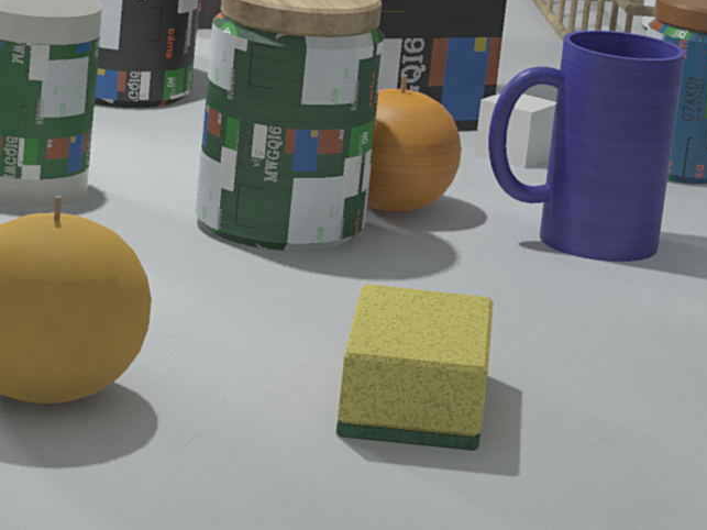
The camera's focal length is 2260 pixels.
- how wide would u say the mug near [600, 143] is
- ~0.098 m
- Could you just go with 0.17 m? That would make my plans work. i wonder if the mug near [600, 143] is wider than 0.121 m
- no
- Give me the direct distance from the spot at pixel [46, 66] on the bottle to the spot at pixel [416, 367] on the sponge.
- ~0.34 m
